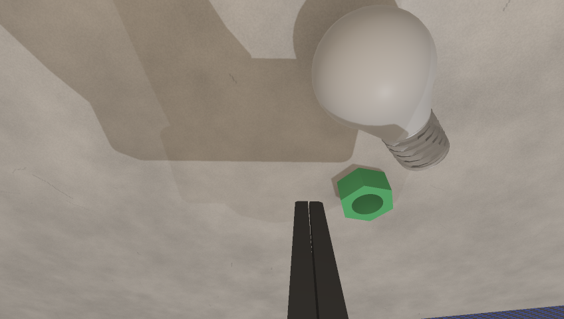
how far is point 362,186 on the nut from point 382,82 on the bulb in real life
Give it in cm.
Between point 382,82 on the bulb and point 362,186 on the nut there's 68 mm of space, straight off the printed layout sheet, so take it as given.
6.8 cm.
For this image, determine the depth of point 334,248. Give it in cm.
About 18.6 cm.
